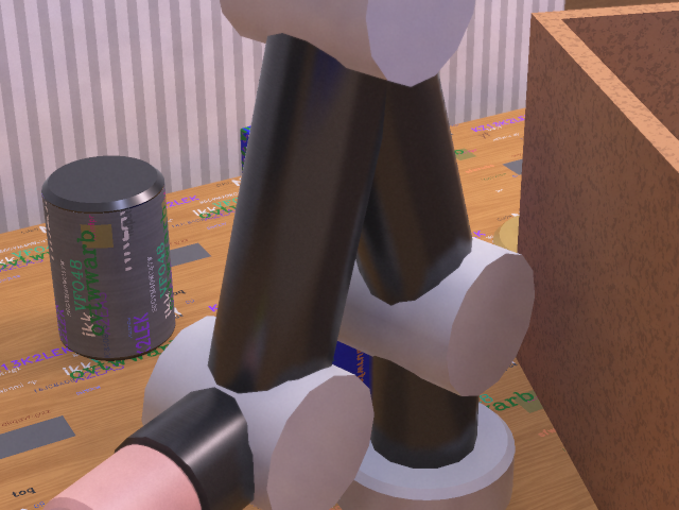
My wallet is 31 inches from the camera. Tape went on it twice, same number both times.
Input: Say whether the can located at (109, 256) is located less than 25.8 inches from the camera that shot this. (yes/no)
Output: no
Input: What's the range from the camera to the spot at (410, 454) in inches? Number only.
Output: 28.3
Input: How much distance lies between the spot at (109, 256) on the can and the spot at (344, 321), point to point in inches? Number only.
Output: 7.8
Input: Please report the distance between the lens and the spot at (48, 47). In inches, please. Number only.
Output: 40.2
